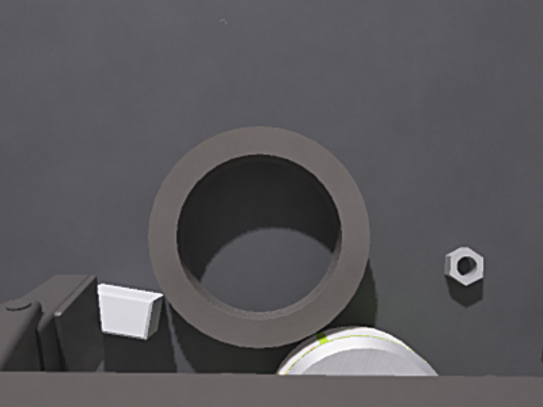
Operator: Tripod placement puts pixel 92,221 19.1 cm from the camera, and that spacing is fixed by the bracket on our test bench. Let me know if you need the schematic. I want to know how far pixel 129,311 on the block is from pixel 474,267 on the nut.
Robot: 12.1 cm
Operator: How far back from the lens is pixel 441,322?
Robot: 19 cm
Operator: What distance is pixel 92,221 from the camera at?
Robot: 19.1 cm
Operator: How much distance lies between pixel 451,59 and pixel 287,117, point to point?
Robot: 6.5 cm
